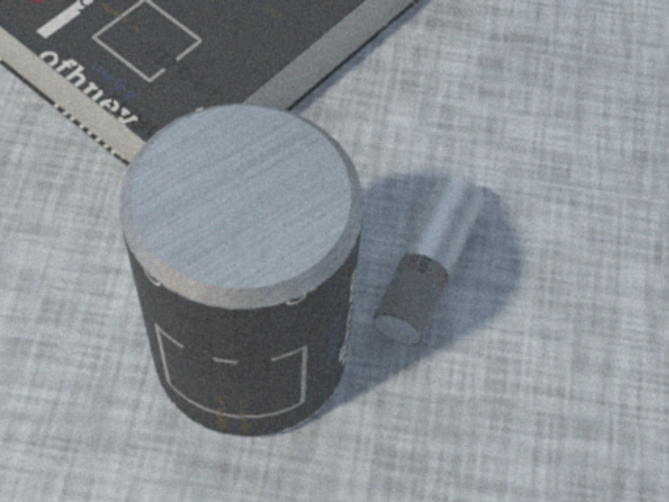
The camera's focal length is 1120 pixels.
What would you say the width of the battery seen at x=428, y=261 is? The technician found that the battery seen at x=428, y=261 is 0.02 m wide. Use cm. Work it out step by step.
Physical span = 2.0 cm, as given
No estimate is needed, so the answer is 2.0 cm.
